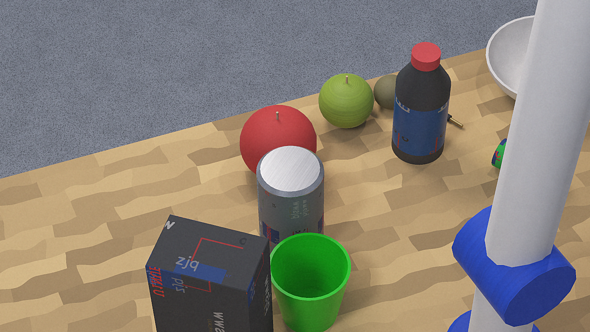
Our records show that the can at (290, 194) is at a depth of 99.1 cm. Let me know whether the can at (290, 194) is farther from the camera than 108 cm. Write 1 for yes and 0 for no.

0

